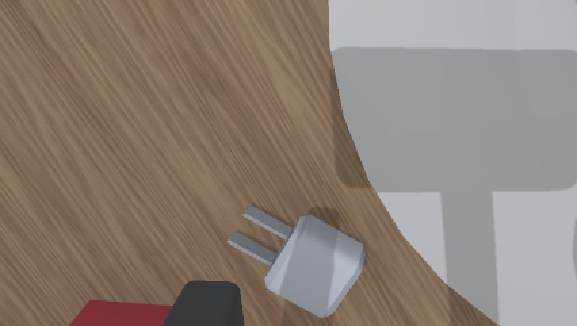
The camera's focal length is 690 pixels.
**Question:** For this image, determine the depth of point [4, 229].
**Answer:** The camera is 11 in from point [4, 229].

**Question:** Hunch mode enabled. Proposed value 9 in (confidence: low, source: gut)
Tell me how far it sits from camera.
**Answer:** Approximately 11 in.

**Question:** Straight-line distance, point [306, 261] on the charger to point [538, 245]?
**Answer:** Around 3 in.

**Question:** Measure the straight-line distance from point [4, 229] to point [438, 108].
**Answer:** 7 in or so.

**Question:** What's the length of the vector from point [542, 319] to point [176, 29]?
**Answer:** The distance is about 6 in.

